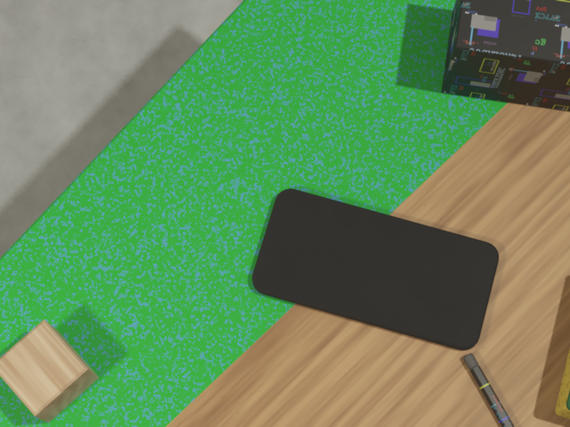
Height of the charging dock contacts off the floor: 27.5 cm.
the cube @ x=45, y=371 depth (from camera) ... 69.9 cm
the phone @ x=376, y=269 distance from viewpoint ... 74.8 cm
